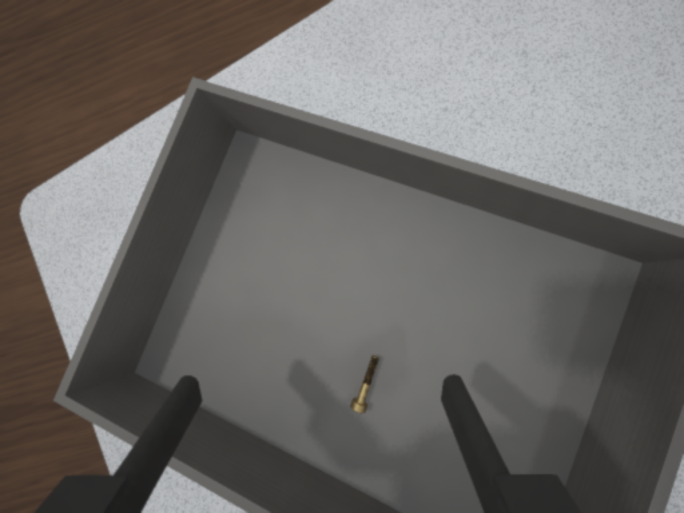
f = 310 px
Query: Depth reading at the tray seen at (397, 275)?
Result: Its depth is about 18.7 cm.
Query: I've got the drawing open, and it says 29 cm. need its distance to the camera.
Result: That's 29 cm.
